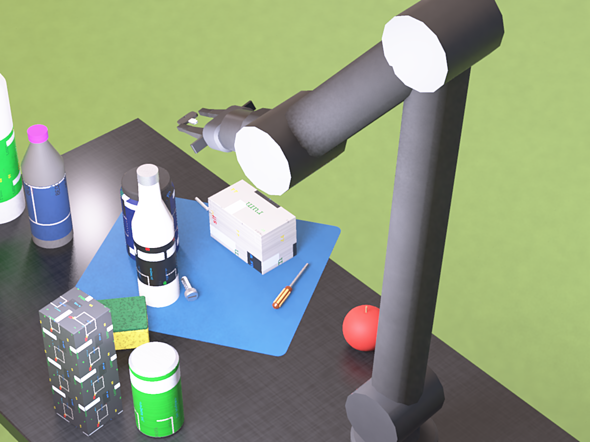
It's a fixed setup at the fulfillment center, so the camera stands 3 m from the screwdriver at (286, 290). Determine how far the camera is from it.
3 m
